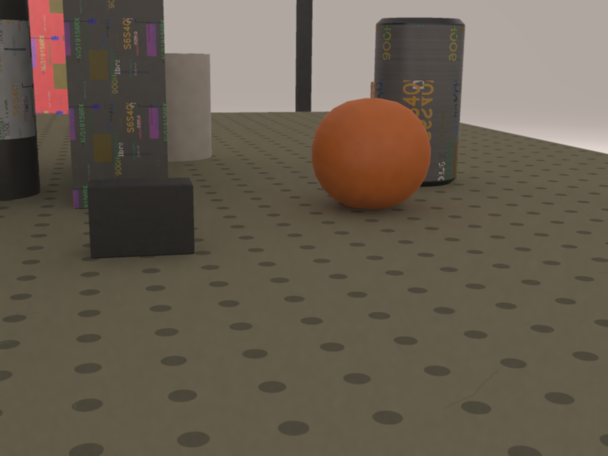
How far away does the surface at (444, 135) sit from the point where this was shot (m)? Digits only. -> 0.575
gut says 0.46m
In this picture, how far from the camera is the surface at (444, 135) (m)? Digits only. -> 0.575
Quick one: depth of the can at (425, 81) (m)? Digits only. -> 0.562
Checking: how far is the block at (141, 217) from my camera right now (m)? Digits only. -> 0.376
